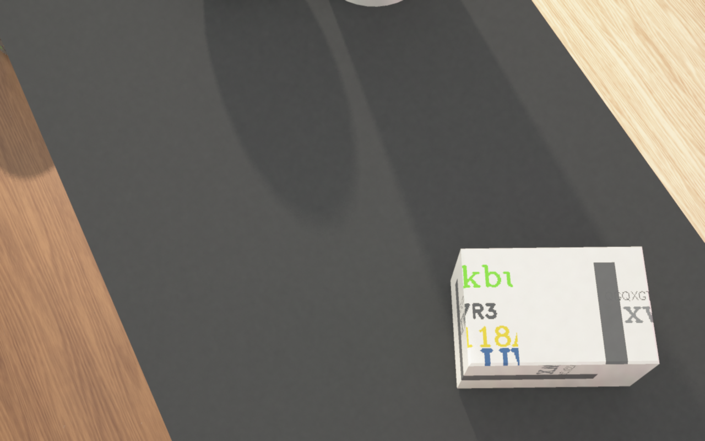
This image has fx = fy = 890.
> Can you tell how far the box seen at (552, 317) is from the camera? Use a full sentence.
Along the camera's viewing axis, the box seen at (552, 317) is 288 millimeters out.
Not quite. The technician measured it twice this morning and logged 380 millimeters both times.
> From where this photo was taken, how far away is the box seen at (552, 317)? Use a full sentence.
The z-distance from the camera to the box seen at (552, 317) is 380 millimeters.
